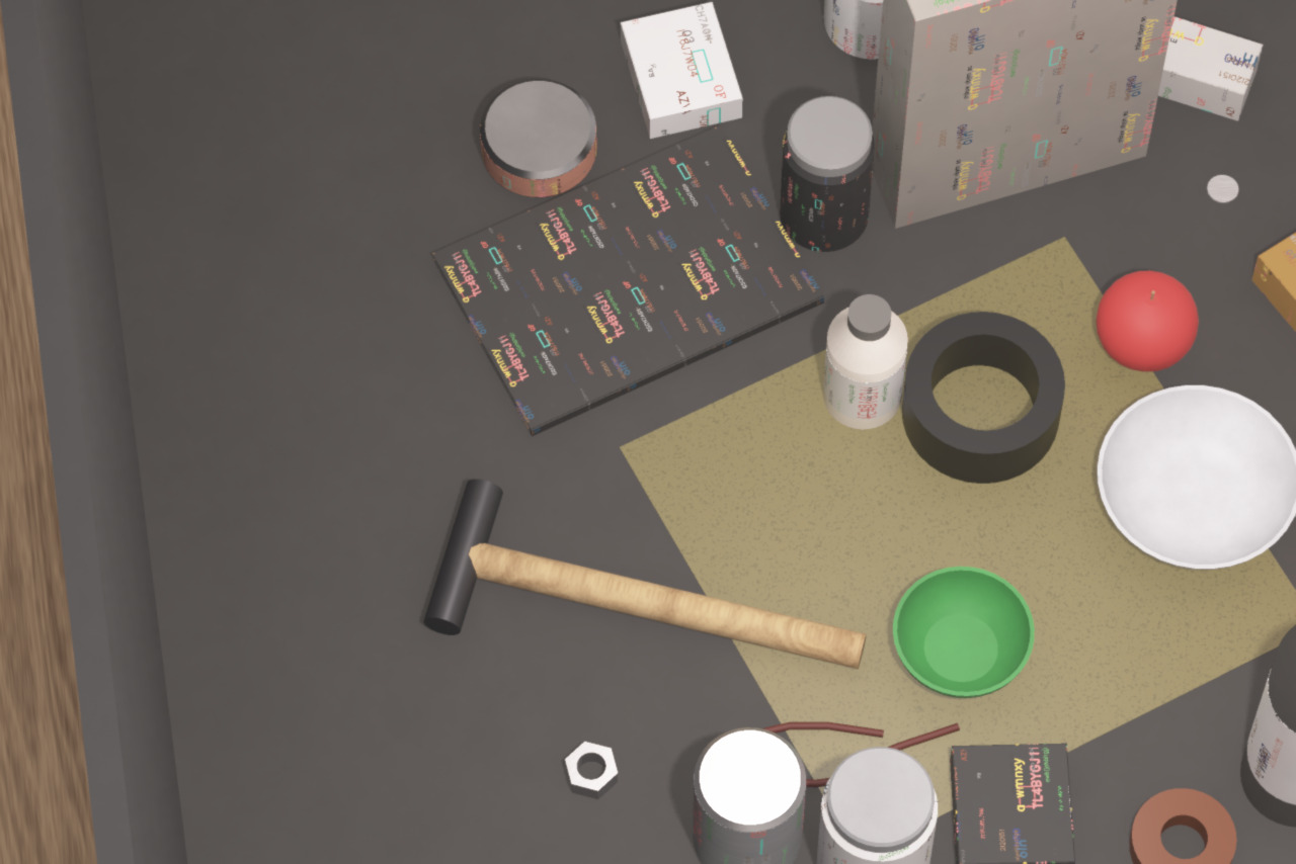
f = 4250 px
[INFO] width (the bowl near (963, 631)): 0.1 m
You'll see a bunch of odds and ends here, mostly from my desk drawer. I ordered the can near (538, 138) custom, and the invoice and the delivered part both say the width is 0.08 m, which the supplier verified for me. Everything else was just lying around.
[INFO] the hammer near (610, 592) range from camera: 2.8 m
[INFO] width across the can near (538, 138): 0.08 m
